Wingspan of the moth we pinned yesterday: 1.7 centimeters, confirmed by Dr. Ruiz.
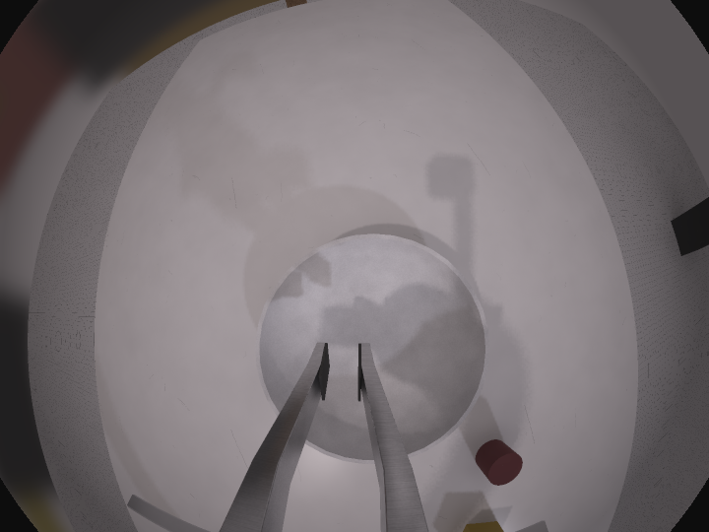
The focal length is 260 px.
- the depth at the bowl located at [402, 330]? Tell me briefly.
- Looks like 18.2 centimeters.
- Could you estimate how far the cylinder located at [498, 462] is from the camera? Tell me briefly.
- Somewhere near 12.2 centimeters.
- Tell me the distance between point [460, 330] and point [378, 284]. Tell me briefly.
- I get 6.8 centimeters.
